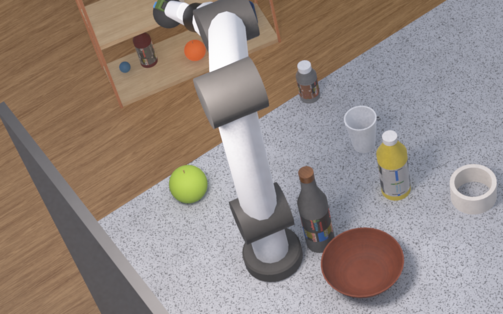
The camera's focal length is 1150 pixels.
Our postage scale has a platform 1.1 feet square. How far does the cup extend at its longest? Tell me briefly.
Roughly 0.3 feet.
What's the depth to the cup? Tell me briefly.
Looks like 8.2 feet.
